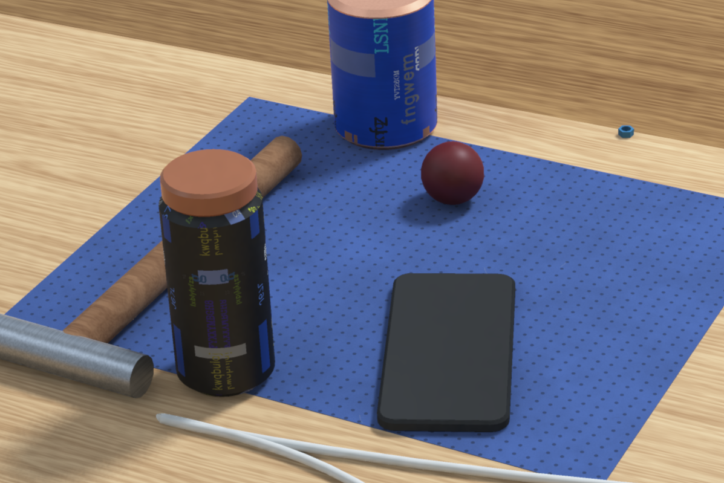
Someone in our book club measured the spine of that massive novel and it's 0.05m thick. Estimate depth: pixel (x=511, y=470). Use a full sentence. Measured from the camera, pixel (x=511, y=470) is 1.31m away.
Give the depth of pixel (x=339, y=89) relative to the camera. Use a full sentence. Measured from the camera, pixel (x=339, y=89) is 1.62m away.
